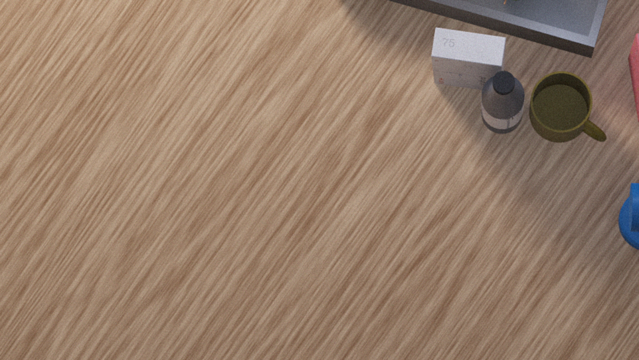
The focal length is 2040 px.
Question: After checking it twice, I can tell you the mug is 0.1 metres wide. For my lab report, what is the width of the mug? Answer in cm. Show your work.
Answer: Real size ~ 10.0 cm (from the question)
No estimate is needed, so the answer is 10.0 cm.
